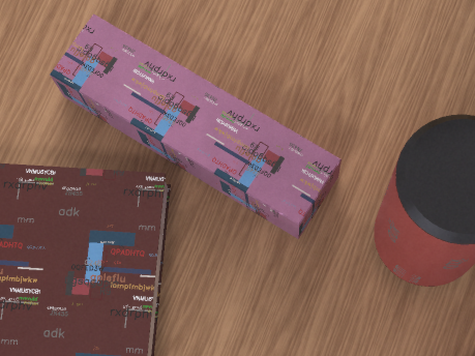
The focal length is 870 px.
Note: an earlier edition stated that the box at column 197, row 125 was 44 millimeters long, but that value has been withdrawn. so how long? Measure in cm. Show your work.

Depth: about 52.1 cm
Opposite edges: (69, 47), (322, 201)
Size in pixels = sqrt((322 - 69)^2 + (201 - 47)^2) = 296 px
True size = depth * size in pixels / focal length = 52.1 * 296 / 870 = 17.7 cm
